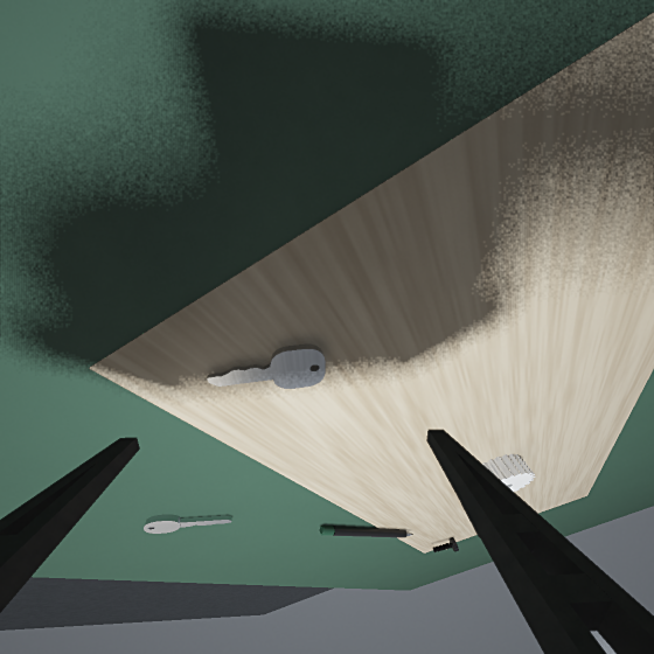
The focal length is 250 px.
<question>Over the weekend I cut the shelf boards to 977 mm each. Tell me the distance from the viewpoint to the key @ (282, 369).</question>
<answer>Depth: 99 mm.</answer>
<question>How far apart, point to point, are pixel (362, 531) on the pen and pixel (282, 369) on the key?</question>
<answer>My estimate is 236 mm.</answer>
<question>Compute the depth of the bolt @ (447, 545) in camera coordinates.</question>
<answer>About 333 mm.</answer>
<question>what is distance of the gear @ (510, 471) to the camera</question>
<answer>It's roughly 192 mm from the lens.</answer>
